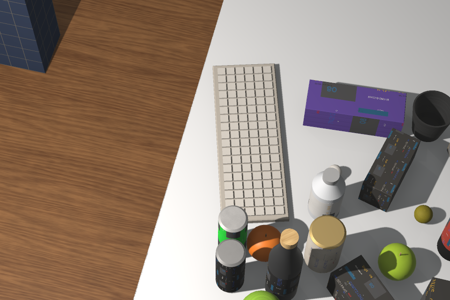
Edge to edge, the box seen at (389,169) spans 6 centimetres.
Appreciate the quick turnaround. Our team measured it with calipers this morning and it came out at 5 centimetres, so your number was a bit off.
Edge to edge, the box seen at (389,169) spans 5 centimetres.
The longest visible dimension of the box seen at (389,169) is 12 centimetres.
